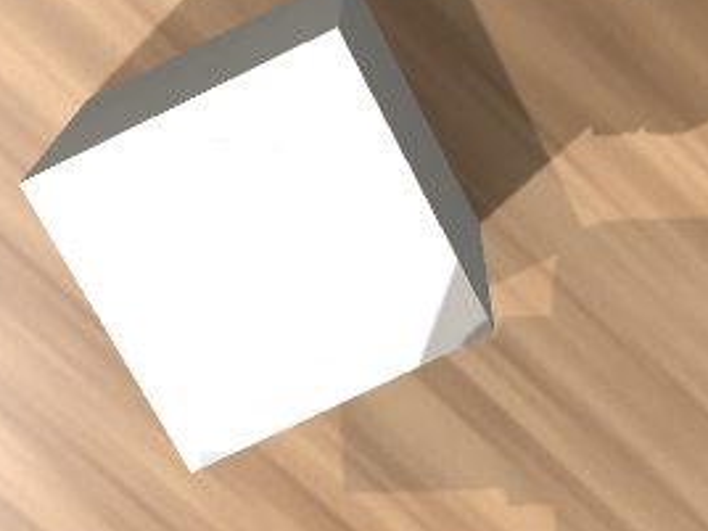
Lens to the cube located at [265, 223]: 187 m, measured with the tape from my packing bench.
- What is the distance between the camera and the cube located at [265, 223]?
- That 187 m doesn't fit this picture. I'd estimate 187 millimeters.
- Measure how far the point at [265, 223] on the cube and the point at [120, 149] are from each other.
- 18 millimeters
